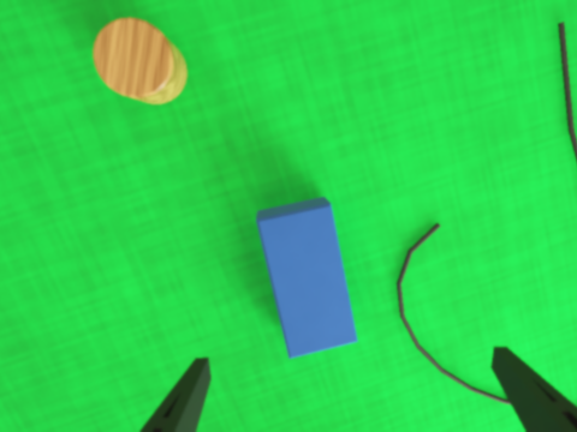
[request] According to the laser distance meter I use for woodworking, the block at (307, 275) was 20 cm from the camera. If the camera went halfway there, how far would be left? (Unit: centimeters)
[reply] 10 cm
